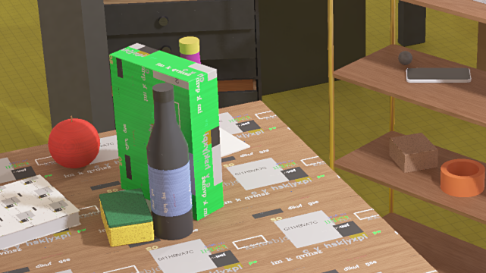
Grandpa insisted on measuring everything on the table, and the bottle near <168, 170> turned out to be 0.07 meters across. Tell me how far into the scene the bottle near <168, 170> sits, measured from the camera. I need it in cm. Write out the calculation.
Physical size ≈ 7.0 cm (from the question)
Endpoints: (148, 163), (188, 160)
Size in the image = √((188 − 148)² + (163 − 160)²) = 40 px
Focal length ≈ 1380 px
Distance from the camera = focal length × physical size / size in the image = 1380 × 7.0 / 40 = 241.5 cm
